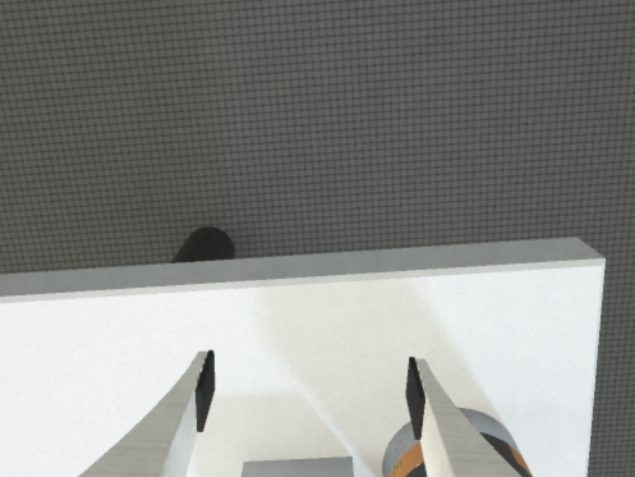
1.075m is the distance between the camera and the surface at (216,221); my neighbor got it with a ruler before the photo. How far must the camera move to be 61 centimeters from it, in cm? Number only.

46.5

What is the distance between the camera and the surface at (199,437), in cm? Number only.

23.6

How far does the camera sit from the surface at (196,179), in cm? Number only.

105.3

